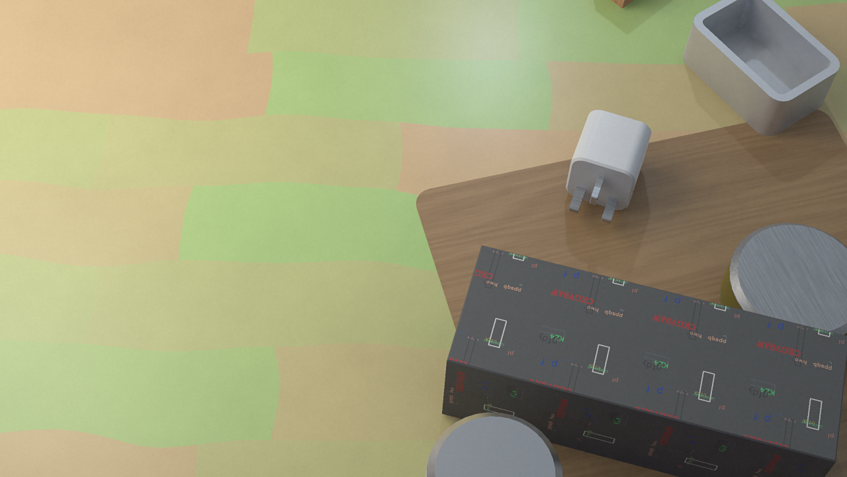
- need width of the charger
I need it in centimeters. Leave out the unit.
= 4.3
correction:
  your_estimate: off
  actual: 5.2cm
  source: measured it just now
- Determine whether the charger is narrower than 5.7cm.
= yep
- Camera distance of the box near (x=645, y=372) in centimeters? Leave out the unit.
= 85.4
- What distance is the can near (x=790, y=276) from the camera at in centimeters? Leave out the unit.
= 94.8
